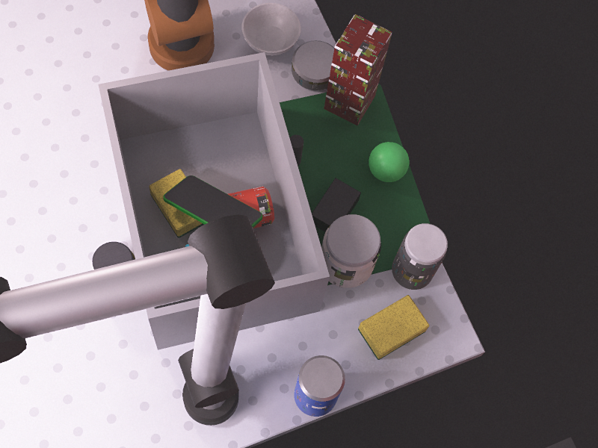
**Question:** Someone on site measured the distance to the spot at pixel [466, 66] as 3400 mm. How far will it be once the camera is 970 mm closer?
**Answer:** 2430 mm.

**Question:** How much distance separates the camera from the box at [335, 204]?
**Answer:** 1991 mm.

